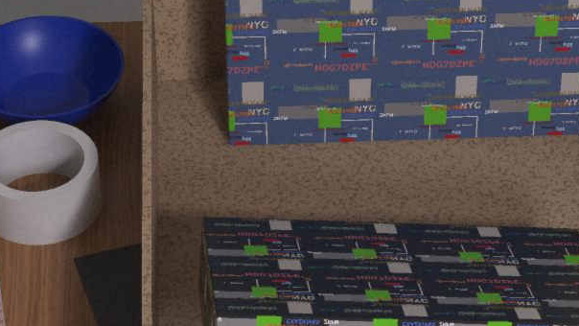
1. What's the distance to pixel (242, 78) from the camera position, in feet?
6.1 feet
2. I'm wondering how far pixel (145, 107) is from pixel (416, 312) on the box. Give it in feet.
1.1 feet
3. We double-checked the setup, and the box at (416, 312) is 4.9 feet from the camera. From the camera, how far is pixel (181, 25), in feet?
6.3 feet
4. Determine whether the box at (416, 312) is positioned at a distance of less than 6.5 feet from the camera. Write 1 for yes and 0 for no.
1
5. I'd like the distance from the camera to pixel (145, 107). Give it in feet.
5.7 feet
